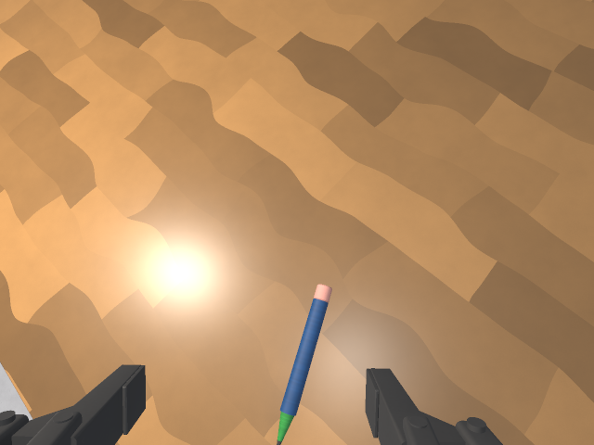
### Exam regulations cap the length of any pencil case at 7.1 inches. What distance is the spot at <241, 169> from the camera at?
16.7 inches

